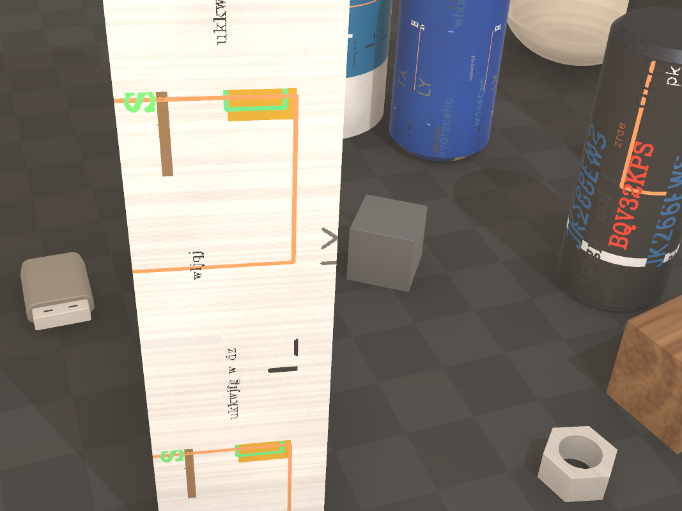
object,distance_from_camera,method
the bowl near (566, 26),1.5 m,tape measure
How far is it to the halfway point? 0.75 m
